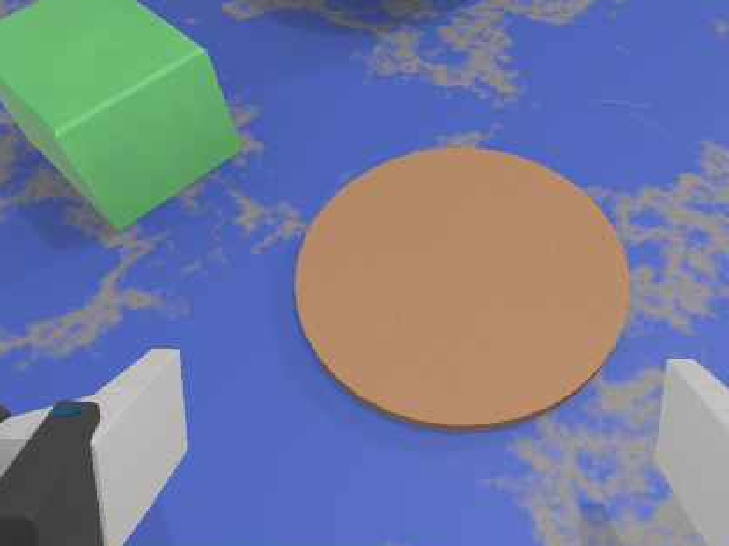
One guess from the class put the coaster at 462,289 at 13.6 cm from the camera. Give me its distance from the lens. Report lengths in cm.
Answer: 18.8 cm.
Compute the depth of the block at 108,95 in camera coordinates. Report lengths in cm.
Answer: I'd say 19.1 cm.
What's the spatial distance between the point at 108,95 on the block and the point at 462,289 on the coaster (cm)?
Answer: It's about 11.7 cm.
